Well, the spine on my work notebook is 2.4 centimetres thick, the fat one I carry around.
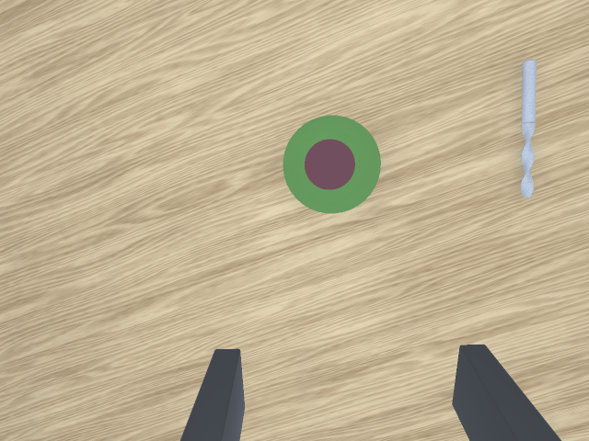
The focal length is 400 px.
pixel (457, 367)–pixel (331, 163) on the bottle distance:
16.7 centimetres
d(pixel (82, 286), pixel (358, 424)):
32.3 centimetres
